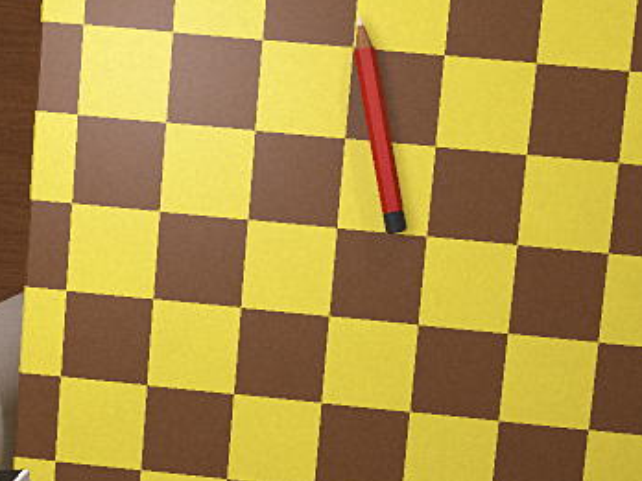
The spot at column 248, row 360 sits 41 cm from the camera.
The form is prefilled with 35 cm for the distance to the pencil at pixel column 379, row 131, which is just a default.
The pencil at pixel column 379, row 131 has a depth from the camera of 38 cm.
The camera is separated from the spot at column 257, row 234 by 40 cm.
